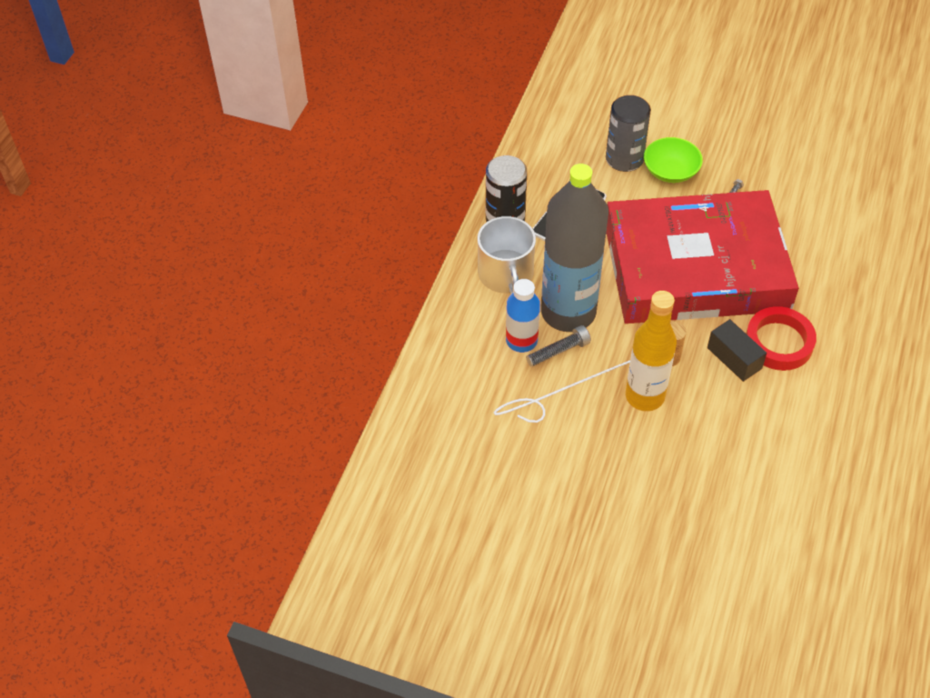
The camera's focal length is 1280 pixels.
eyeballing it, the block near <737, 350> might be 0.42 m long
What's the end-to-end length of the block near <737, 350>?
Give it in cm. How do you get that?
Distance from the camera ~ 193.0 cm
Endpoints: (714, 329), (758, 370)
Span in the image = sqrt((758 - 714)**2 + (370 - 329)**2) = 60 px
Actual span = distance from the camera * span in the image / focal length = 193.0 * 60 / 1280 = 9.0 cm
